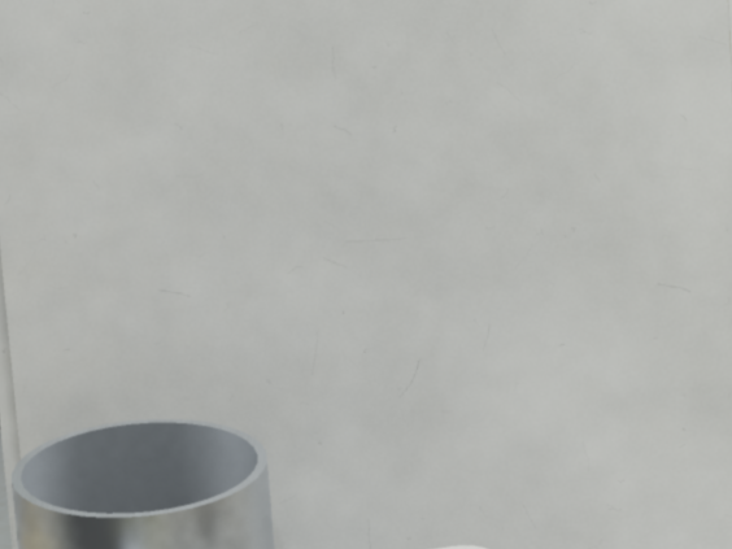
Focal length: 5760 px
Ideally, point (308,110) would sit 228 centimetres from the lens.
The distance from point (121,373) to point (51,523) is 11 centimetres.
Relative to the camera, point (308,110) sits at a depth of 186 centimetres.
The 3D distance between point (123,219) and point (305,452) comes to 10 centimetres.
